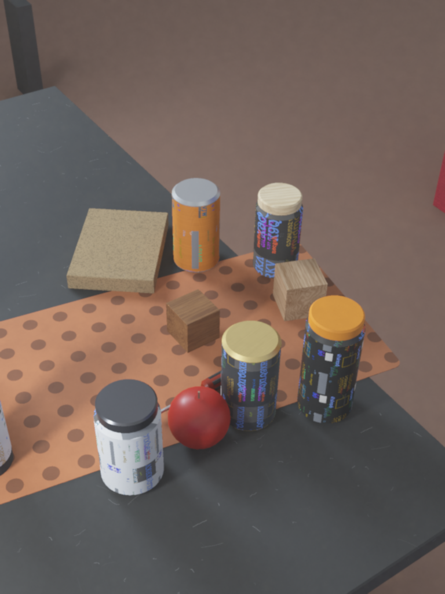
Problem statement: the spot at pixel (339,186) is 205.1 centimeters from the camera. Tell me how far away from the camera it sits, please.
205.1 centimeters
